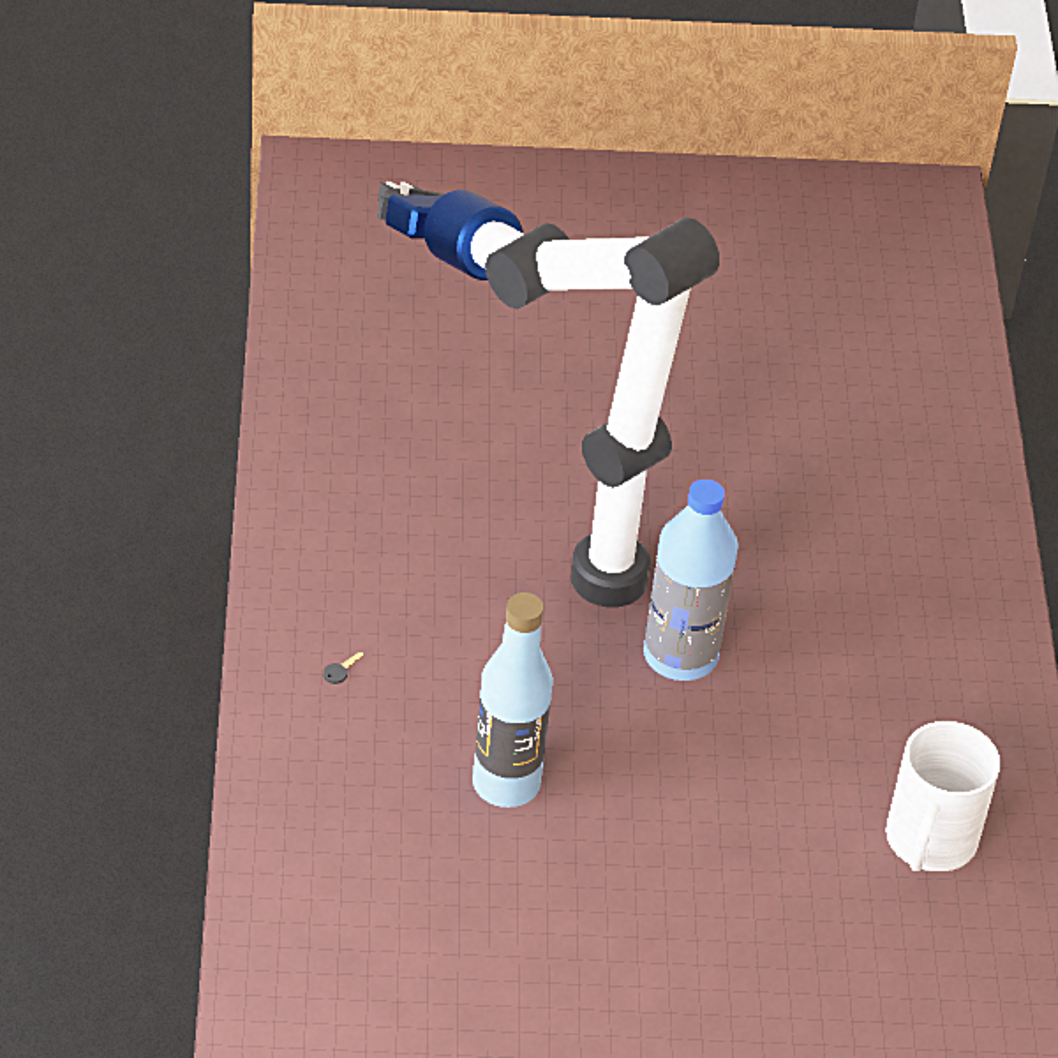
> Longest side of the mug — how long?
About 0.13 m.
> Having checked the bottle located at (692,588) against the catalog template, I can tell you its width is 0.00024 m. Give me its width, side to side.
Roughly 0.07 m. The 0.00024 m figure must have the wrong number or unit.
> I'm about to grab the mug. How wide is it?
About 0.08 m.
